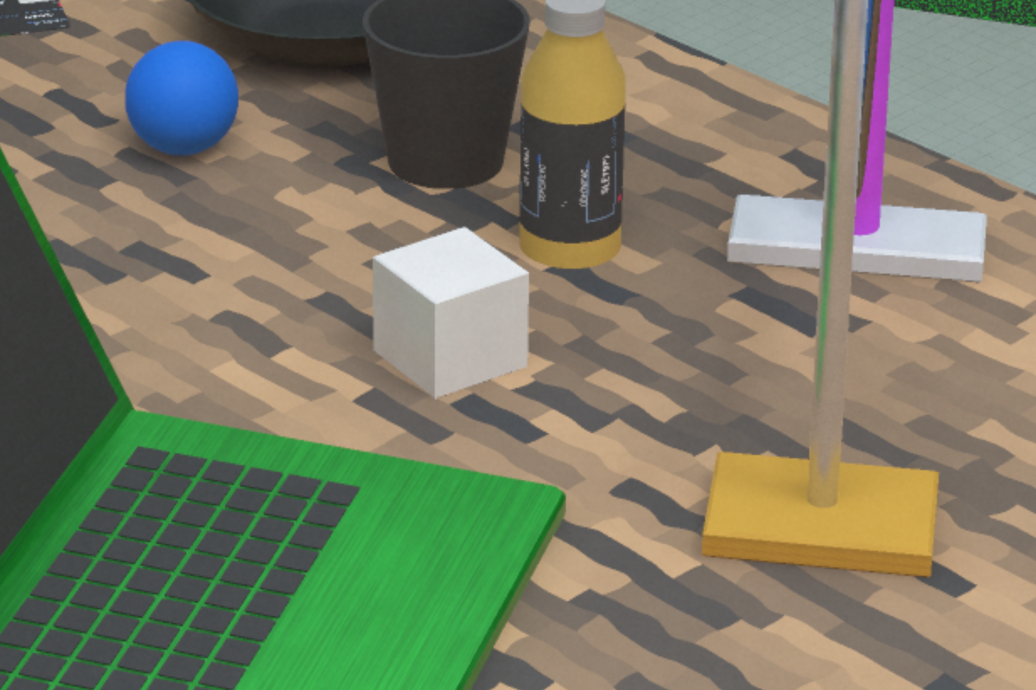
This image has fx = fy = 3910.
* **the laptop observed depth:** 179cm
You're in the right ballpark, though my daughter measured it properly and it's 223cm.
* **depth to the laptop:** 223cm
